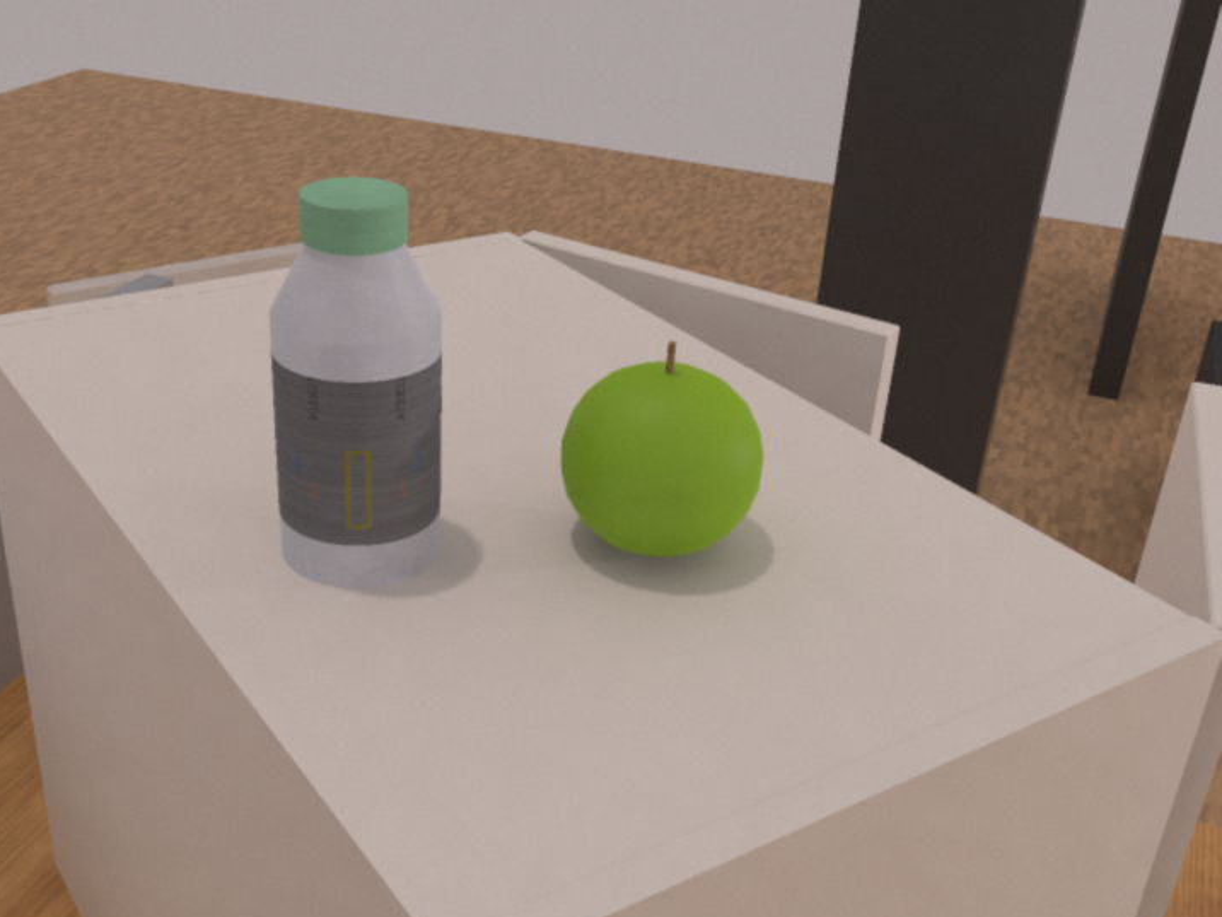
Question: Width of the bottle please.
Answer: 4.8cm.

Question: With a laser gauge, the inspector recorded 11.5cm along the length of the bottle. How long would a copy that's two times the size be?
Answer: 23cm.

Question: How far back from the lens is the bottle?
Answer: 38.9cm.

